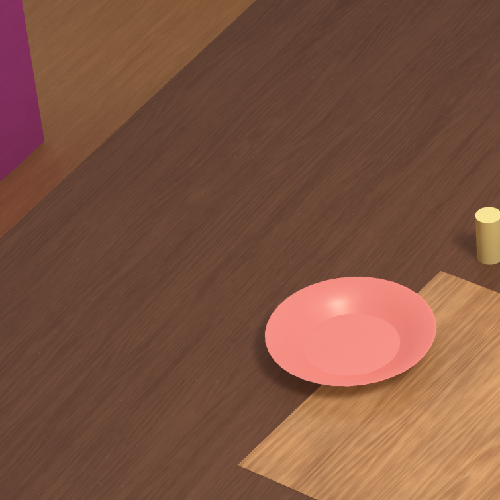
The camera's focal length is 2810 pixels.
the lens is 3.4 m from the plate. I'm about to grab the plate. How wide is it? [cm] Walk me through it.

Distance ≈ 340.0 cm (your figure)
Opposite edges: (265, 331), (435, 331)
Size in the image = 435 - 265 = 170 px
Physical size = distance × size in the image / focal length = 340.0 × 170 / 2810 = 20.6 cm
